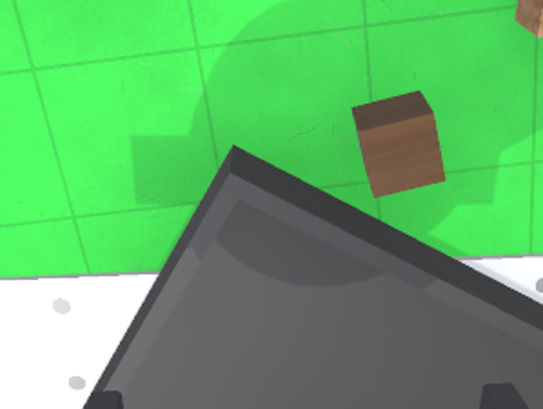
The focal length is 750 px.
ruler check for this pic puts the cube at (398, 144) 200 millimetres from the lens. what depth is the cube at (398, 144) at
200 millimetres.
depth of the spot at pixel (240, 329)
Roughly 243 millimetres.
